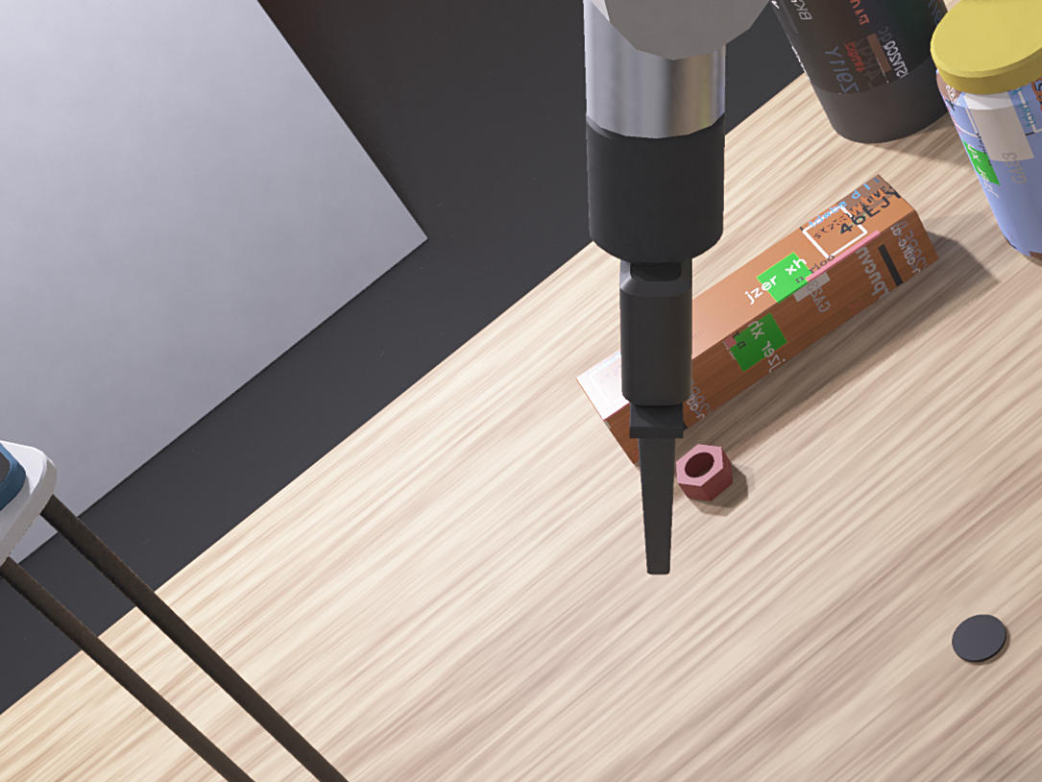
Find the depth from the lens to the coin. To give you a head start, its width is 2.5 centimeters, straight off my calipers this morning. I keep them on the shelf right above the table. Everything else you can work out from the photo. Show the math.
Actual size = 2.5 cm (from the question)
Edges: (954, 650), (1004, 625)
Size in pixels = sqrt((1004 - 954)^2 + (650 - 625)^2) = 56 px
Focal length: about 1940 px
Distance = focal length * actual size / size in pixels = 1940 * 2.5 / 56 = 86.6 cm
